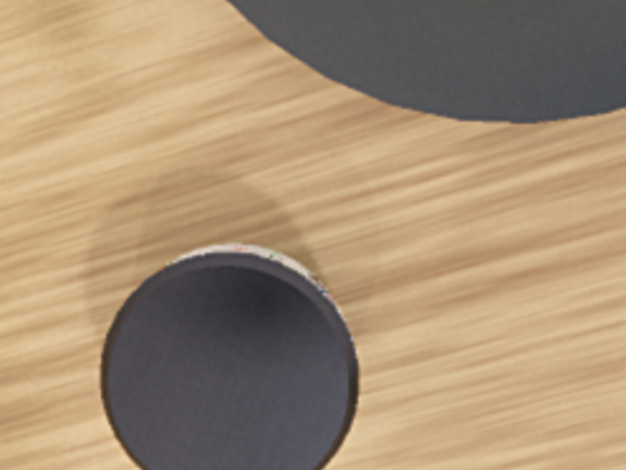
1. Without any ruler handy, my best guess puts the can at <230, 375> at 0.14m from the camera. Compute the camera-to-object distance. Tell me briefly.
0.197m.
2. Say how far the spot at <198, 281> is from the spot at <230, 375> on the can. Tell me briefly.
About 0.032m, straight-line.
